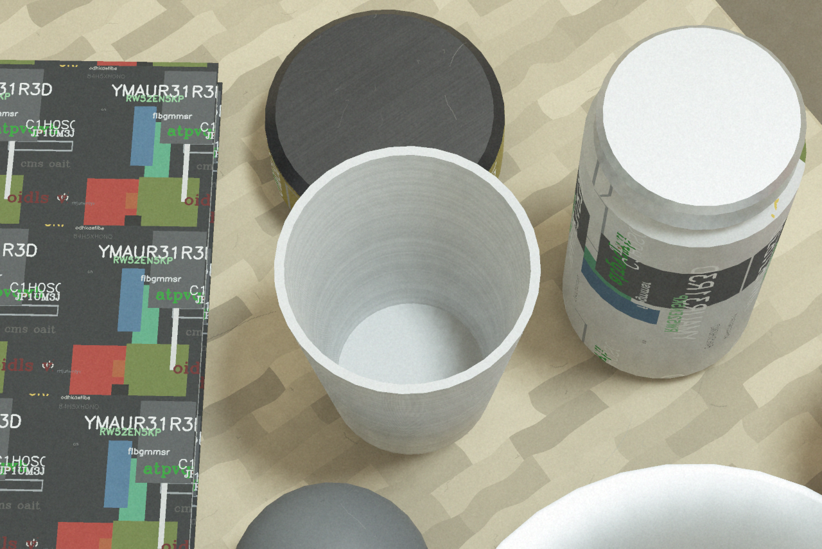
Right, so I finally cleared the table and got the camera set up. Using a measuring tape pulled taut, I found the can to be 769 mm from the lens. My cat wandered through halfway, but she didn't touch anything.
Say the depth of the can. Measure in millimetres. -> 769 mm
